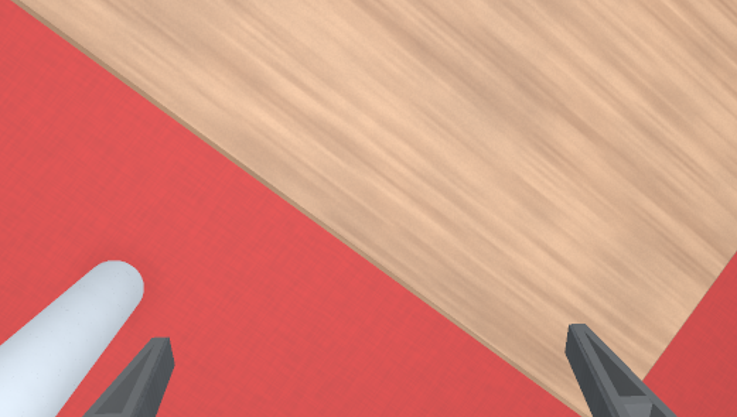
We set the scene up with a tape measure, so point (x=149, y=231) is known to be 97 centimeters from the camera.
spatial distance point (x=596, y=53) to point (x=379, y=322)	85 centimeters
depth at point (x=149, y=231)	97 centimeters
